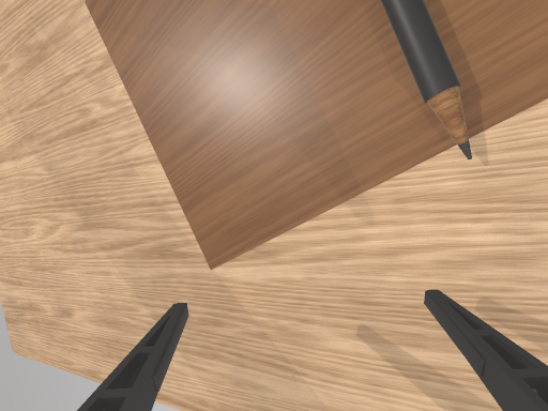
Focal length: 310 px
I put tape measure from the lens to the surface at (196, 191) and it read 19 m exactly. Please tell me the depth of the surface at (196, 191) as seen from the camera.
Roughly 0.231 m. The 19 m figure must have the wrong number or unit.
